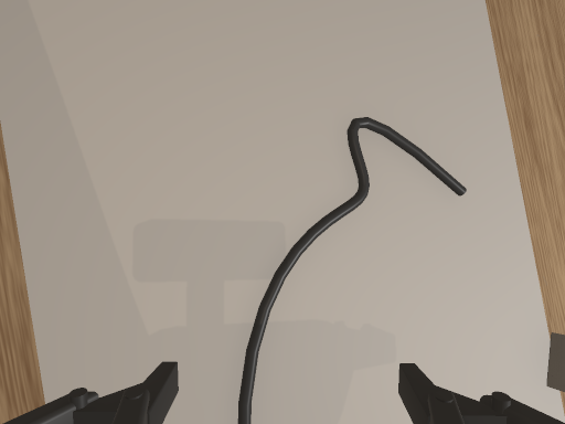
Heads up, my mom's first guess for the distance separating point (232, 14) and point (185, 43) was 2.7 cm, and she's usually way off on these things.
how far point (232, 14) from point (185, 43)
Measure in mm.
32 mm
